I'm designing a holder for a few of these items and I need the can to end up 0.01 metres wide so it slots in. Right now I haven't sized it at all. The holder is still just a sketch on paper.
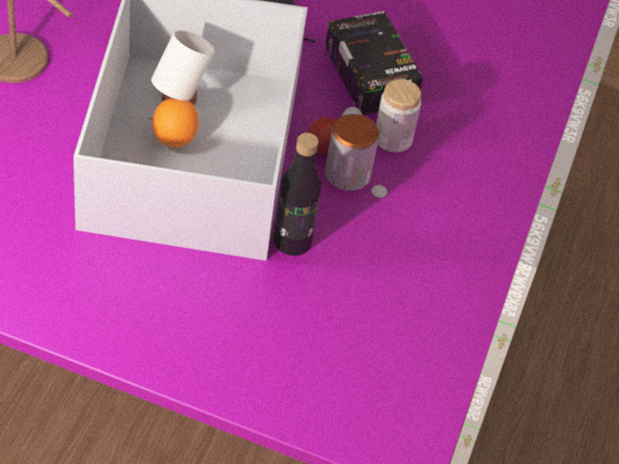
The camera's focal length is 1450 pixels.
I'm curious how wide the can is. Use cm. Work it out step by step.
Depth ~ 228.1 cm
Edges: (329, 148), (374, 156)
Apparent size = sqrt((374 - 329)**2 + (156 - 148)**2) = 46 px
Real size = depth * apparent size / focal length = 228.1 * 46 / 1450 = 7.2 cm
